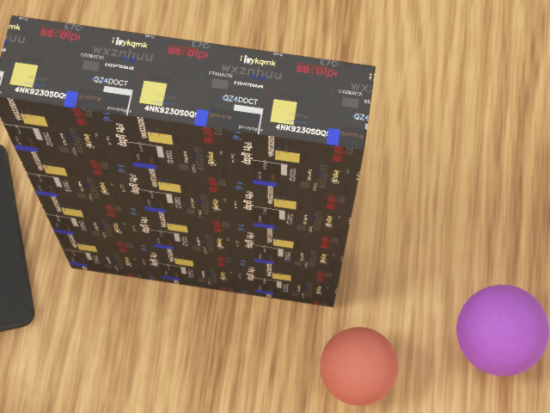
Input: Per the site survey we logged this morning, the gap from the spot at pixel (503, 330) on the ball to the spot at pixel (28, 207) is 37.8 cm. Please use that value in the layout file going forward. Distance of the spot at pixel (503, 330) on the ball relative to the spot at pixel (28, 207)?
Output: 37.8 cm
